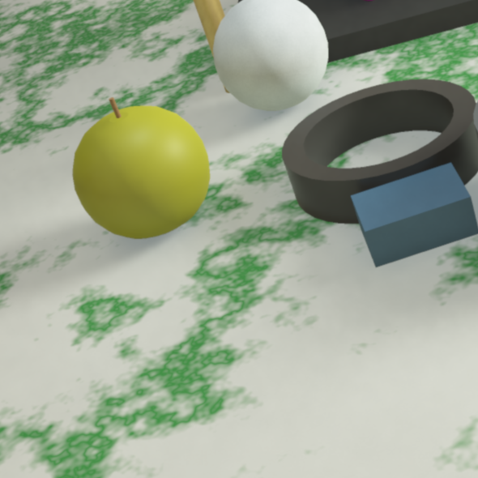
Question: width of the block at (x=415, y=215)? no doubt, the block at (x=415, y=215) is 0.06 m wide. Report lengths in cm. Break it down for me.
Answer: True size ≈ 6.0 cm (from the question)
There's nothing to calculate: the width is 6.0 cm.
